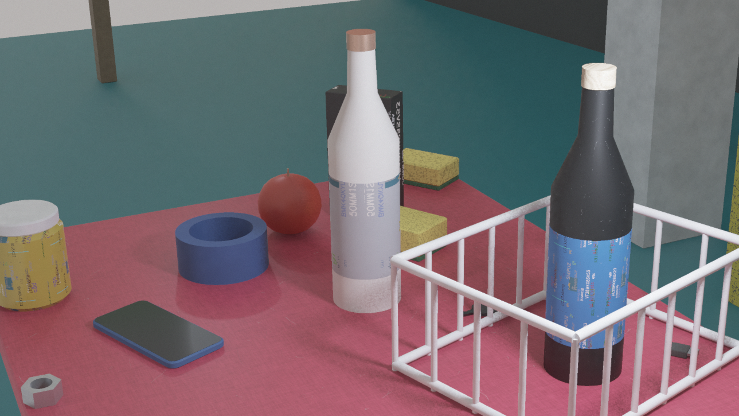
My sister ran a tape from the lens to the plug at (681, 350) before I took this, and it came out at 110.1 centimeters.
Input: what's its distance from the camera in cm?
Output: 110.1 centimeters
